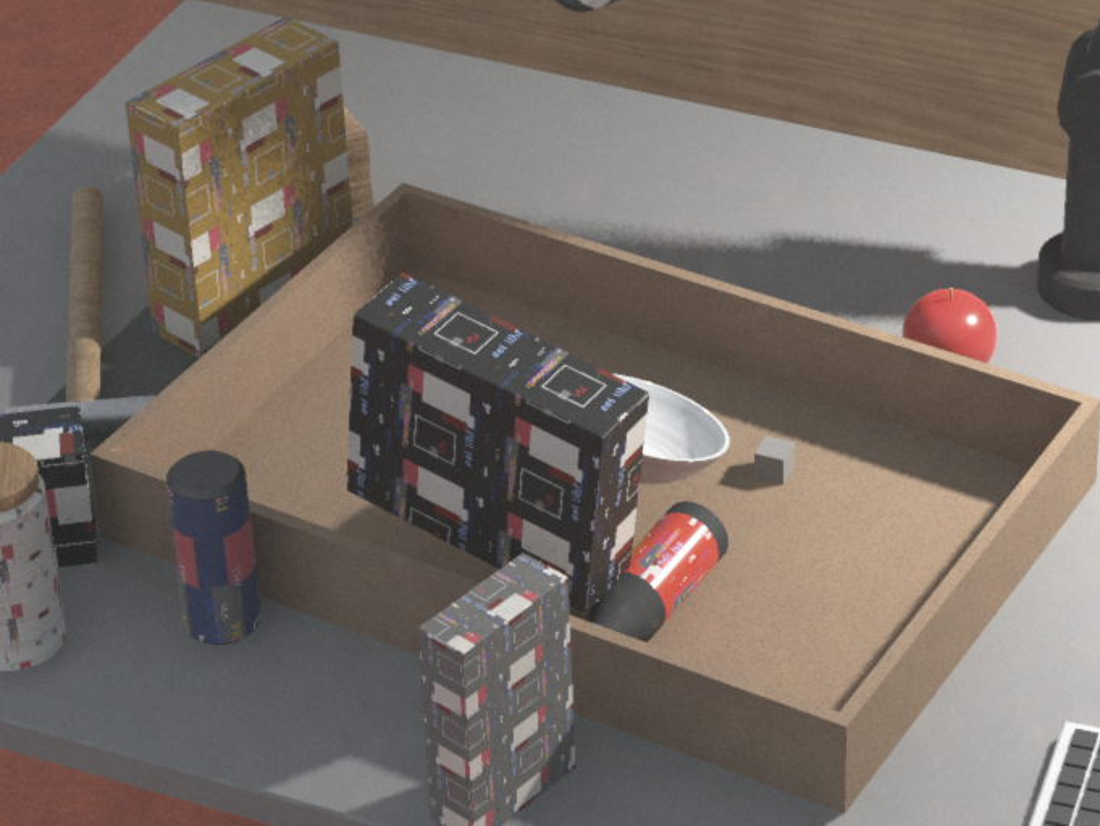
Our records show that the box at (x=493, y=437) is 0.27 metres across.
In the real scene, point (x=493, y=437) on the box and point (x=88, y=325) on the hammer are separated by 0.64 metres, point to point.
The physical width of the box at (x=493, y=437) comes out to 0.27 metres.
